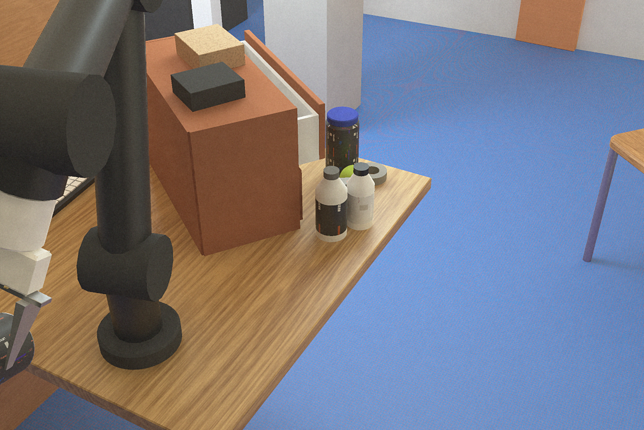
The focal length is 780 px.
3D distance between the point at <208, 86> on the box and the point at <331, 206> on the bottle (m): 0.32
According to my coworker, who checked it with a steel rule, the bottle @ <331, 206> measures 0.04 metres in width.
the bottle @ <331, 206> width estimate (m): 0.04
